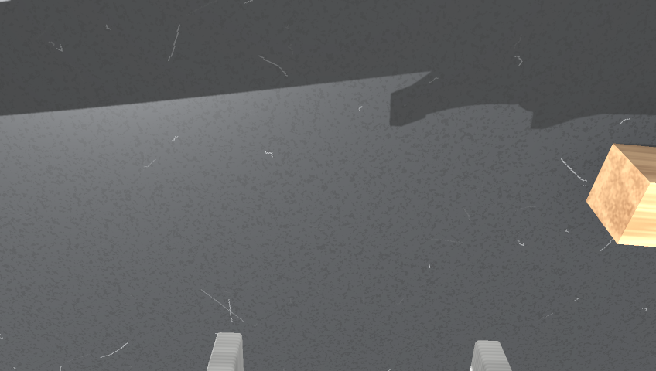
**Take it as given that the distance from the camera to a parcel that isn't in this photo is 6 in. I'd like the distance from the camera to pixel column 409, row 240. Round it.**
12 in.

